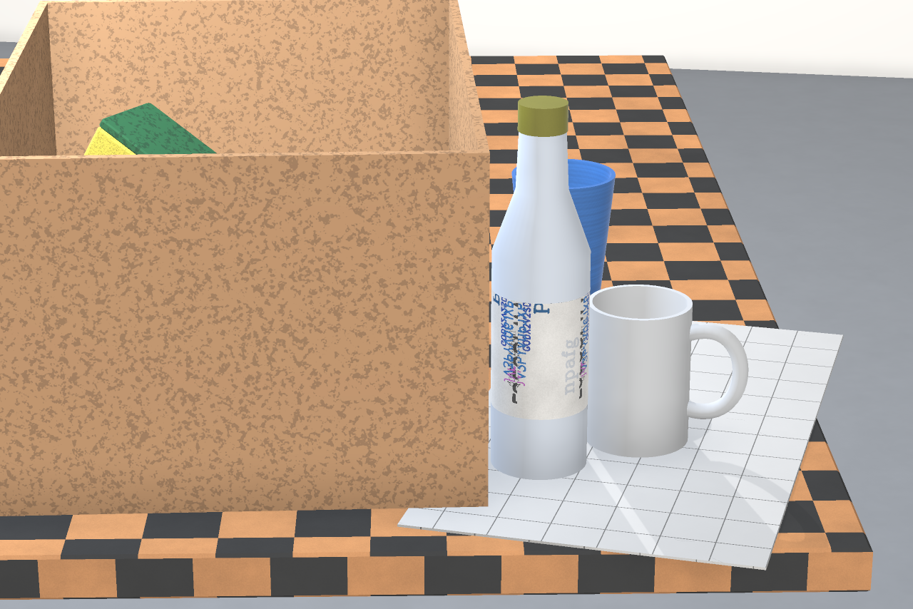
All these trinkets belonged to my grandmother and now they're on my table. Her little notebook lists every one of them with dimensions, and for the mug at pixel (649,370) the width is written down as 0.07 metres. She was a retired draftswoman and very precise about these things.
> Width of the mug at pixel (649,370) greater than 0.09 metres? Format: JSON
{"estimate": false}
